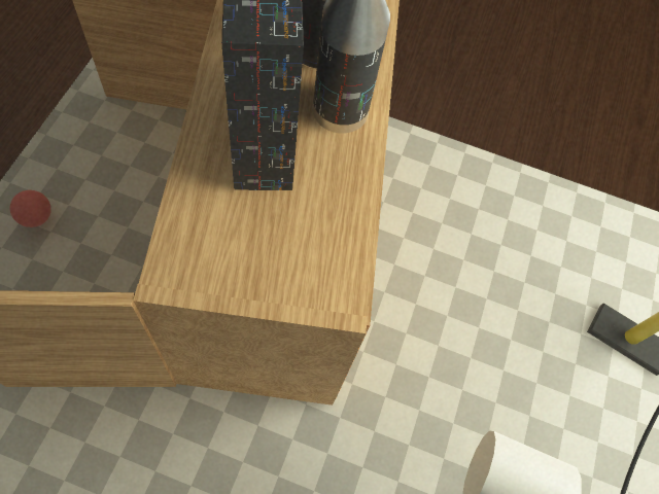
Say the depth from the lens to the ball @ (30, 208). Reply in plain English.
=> 91.5 cm or so.
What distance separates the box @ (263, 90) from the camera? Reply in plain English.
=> 50.8 cm from the camera.
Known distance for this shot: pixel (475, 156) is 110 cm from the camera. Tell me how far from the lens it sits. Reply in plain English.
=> Based on your figure, 110 cm.
